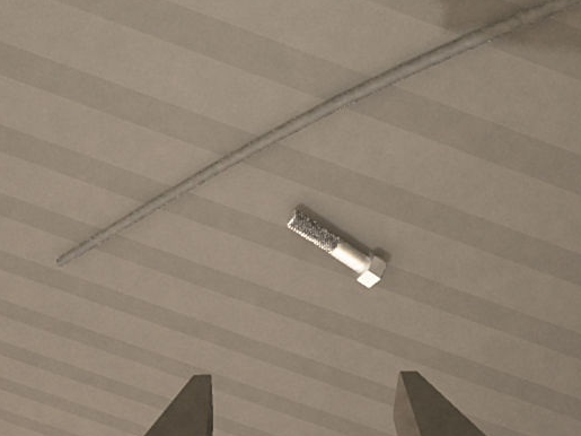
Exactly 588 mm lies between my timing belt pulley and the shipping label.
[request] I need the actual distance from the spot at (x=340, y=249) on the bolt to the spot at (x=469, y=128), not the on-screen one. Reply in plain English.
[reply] About 106 mm, straight-line.
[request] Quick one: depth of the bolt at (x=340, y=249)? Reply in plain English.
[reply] The depth is 388 mm.
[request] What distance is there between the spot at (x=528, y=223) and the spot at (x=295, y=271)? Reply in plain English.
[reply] I get 150 mm.
